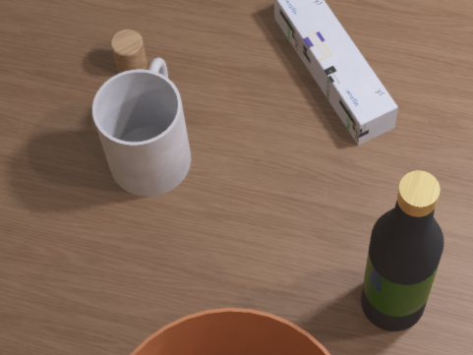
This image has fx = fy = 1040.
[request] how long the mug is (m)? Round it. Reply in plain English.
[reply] around 0.12 m
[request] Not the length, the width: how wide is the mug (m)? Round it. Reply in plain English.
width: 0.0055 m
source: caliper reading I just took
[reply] That 0.0055 m doesn't fit this picture. I'd estimate 0.08 m.
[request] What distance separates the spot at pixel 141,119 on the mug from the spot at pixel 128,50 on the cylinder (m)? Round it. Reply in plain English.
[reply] approx 0.07 m
